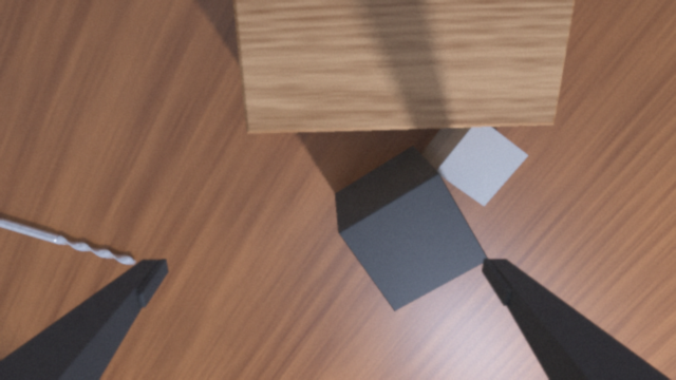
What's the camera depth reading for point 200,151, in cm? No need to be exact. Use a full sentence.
The camera is separated from point 200,151 by 19 centimetres.
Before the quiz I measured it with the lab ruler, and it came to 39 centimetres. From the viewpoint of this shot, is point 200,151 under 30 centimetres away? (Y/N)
N
